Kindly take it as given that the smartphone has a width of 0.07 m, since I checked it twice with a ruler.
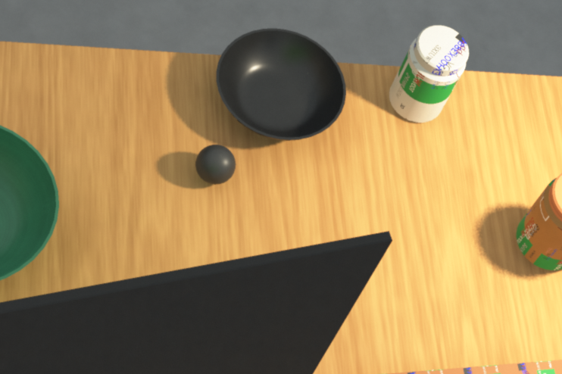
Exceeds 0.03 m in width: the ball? Yes.
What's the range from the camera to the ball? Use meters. 1.42
